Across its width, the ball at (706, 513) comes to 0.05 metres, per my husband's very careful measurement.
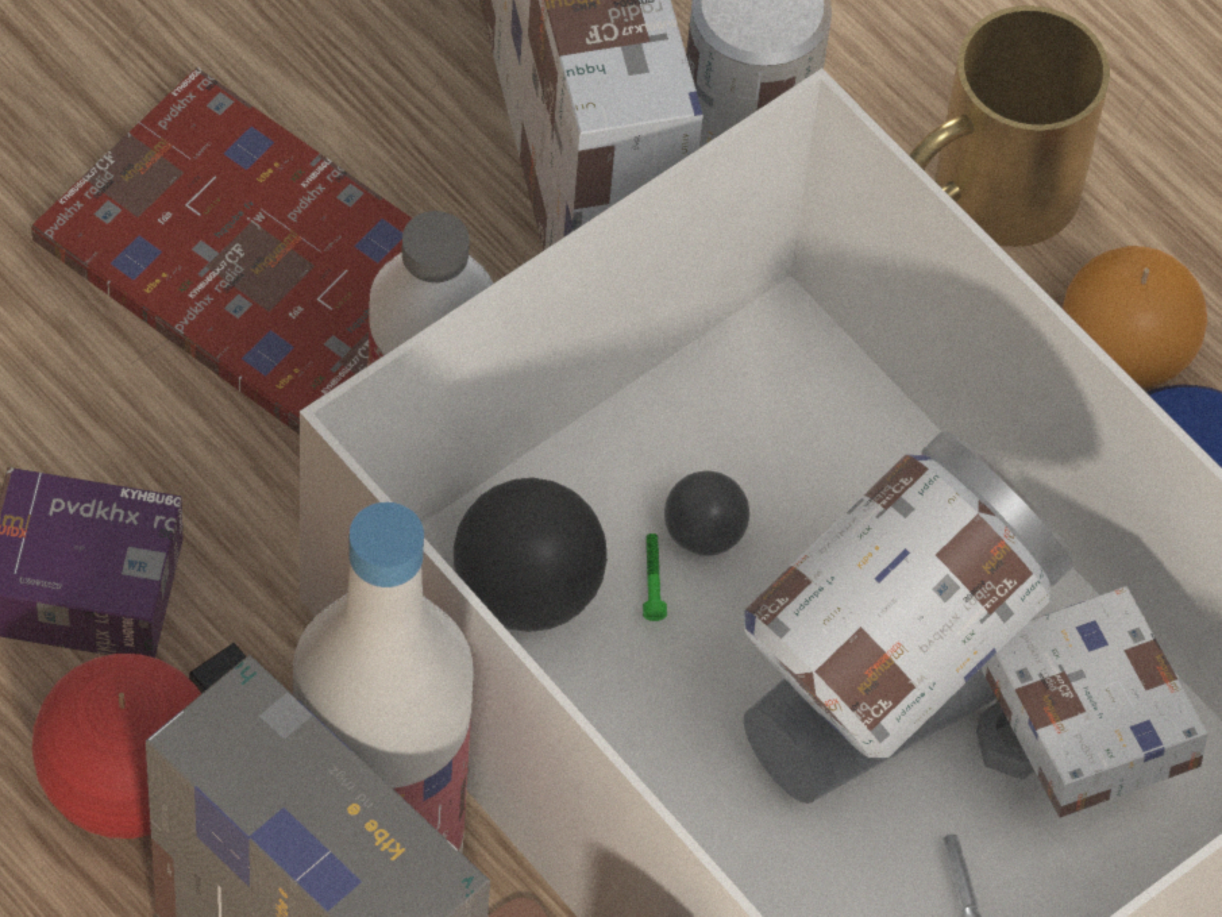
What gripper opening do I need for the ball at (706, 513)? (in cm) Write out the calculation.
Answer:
True size ≈ 5.0 cm (your figure)
So the width is 5.0 cm.
